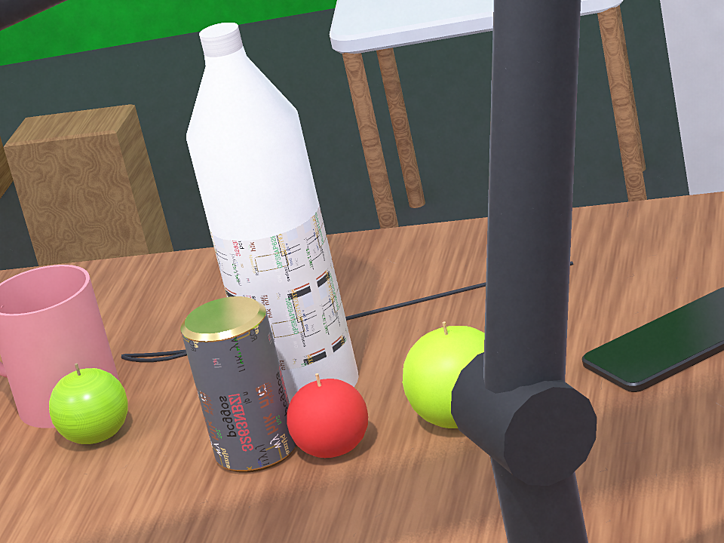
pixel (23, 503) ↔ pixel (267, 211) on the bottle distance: 30 cm.
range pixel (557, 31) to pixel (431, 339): 46 cm.
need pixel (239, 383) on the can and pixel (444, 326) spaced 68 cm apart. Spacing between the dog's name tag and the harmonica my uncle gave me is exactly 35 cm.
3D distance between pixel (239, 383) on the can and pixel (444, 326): 16 cm.
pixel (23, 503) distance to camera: 171 cm.
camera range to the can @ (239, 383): 164 cm.
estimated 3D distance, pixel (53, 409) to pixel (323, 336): 22 cm.
